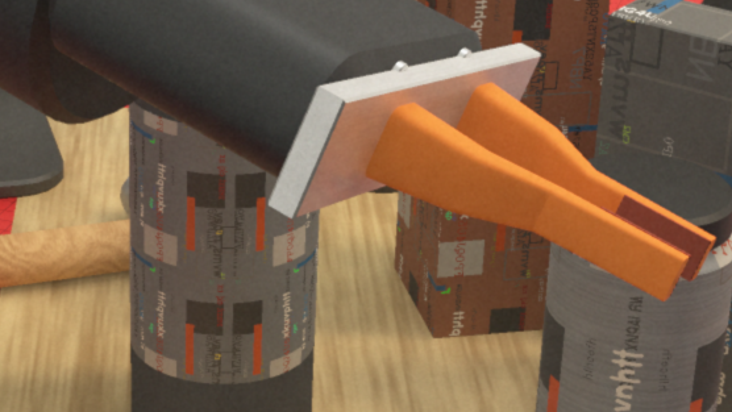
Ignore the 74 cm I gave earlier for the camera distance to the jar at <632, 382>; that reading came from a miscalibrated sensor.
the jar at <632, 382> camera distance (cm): 66
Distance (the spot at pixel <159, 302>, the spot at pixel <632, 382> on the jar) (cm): 19
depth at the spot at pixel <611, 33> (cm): 74
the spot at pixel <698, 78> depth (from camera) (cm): 73
